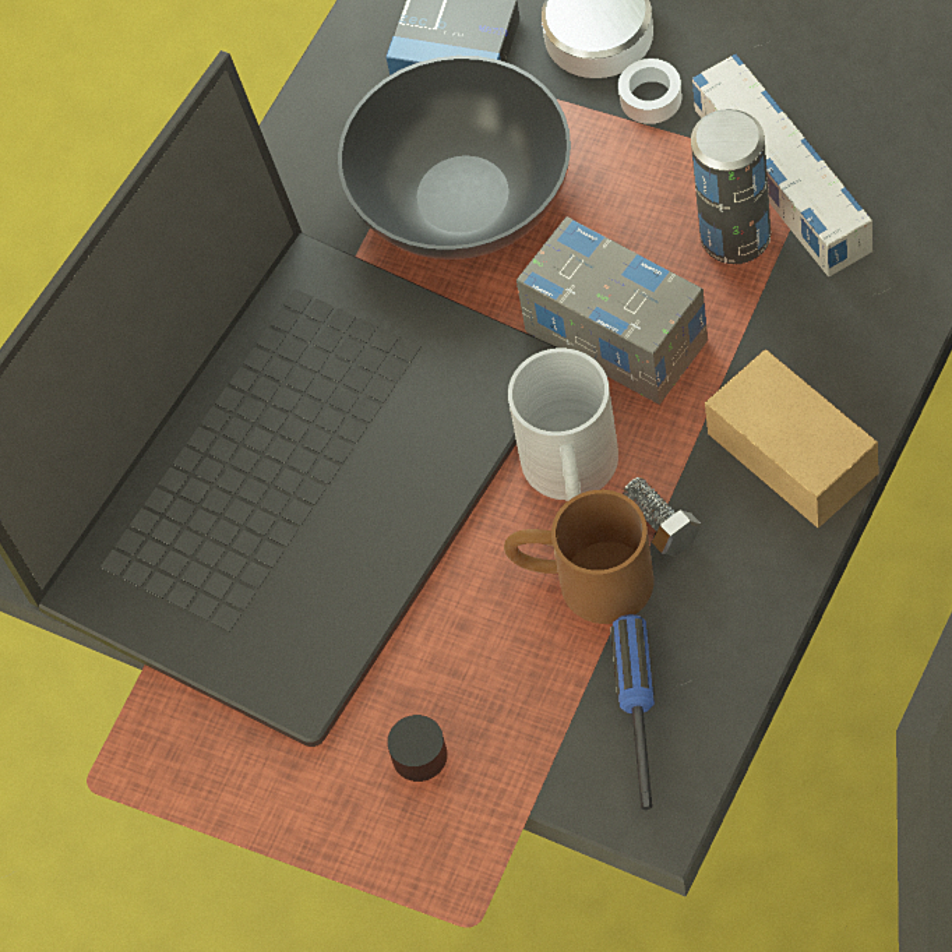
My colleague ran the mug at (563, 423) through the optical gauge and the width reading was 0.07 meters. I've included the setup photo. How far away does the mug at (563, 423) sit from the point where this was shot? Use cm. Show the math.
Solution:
Physical size = 7.0 cm (given)
Edge pixels: (516, 432), (612, 414)
Size in pixels = √((612 − 516)² + (432 − 414)²) = 98 px
Focal length ≈ 3460 px
Distance from the camera = focal length × physical size / size in pixels = 3460 × 7.0 / 98 = 247.1 cm
